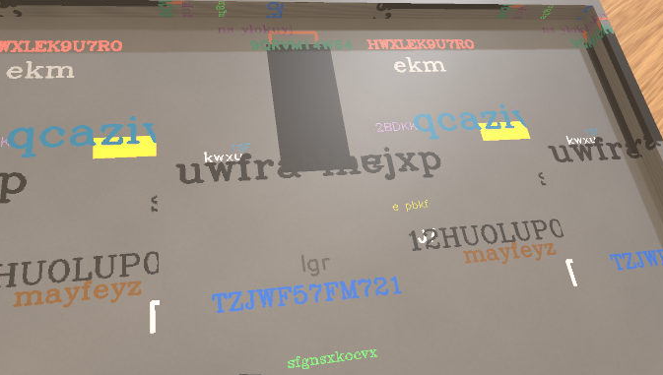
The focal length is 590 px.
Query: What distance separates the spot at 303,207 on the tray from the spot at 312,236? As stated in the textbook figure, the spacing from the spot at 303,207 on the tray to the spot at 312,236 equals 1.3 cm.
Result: From what you told me, 1.3 cm.
